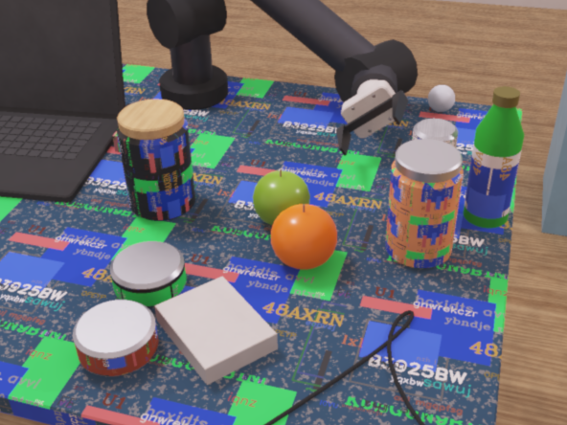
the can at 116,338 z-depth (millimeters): 750
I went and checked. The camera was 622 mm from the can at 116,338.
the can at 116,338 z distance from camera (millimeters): 622
